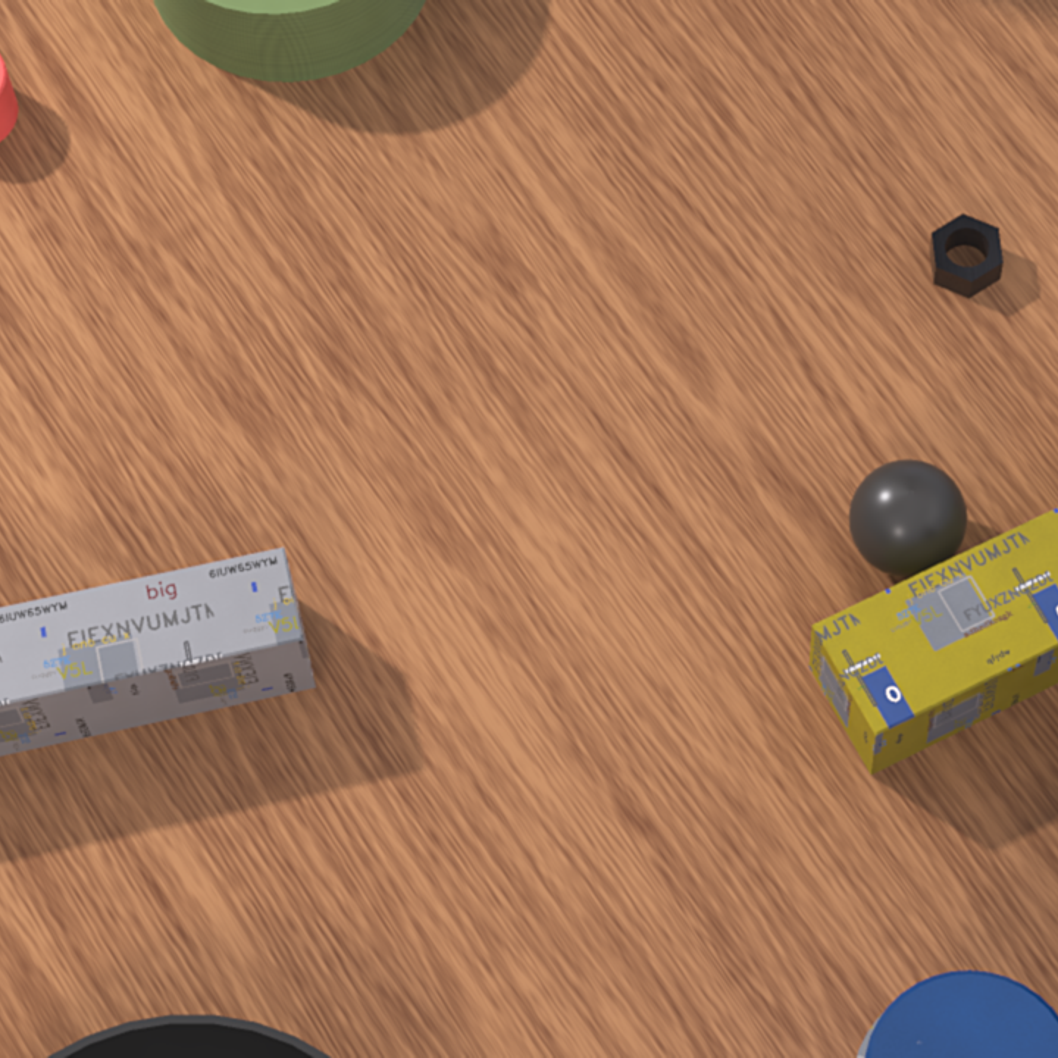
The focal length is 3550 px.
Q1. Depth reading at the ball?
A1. 1.26 metres.

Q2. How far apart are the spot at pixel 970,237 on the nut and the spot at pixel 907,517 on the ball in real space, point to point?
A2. 0.14 metres.

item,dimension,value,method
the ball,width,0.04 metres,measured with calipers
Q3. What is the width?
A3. 0.04 metres.

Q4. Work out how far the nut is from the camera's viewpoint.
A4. 1.27 metres.

